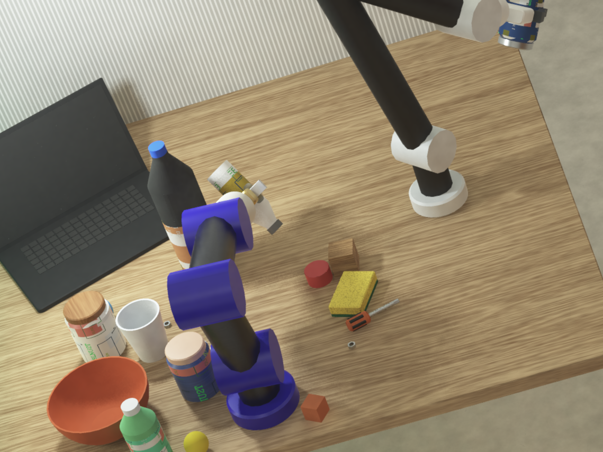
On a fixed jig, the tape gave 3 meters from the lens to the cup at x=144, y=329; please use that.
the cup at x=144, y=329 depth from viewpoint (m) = 3
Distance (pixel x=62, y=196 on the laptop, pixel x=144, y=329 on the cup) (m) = 0.51
